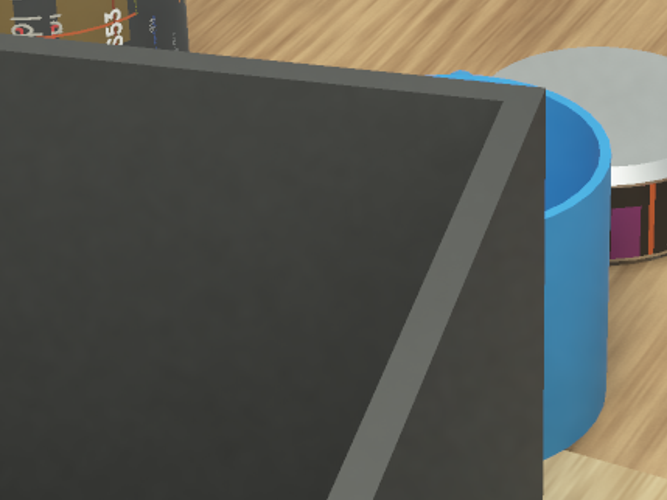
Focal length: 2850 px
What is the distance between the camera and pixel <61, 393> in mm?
677 millimeters.

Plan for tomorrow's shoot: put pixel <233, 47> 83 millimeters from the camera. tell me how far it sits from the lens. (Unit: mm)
999 millimeters.

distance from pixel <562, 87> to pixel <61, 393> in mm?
270 millimeters.

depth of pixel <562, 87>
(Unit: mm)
894 millimeters.

